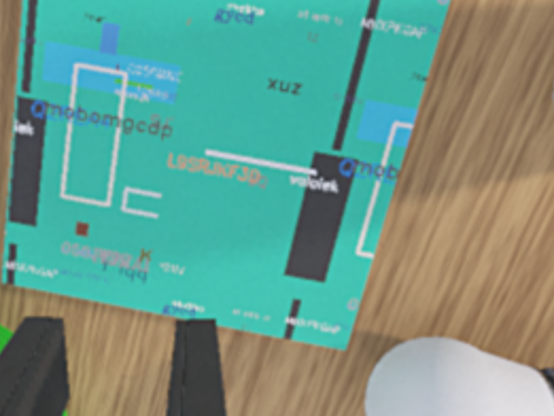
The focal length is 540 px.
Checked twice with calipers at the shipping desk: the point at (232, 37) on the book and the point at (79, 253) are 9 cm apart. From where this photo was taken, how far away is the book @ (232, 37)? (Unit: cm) 16 cm.
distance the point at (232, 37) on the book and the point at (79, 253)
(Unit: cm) 9 cm.
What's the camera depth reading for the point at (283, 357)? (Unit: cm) 22 cm.
